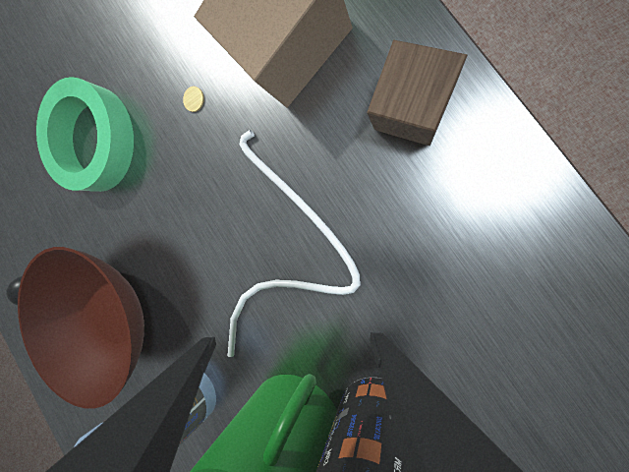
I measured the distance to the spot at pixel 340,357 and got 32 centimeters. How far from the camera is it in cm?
32
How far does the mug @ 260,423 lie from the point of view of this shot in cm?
27
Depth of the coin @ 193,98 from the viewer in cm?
34
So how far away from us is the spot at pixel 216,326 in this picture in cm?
37
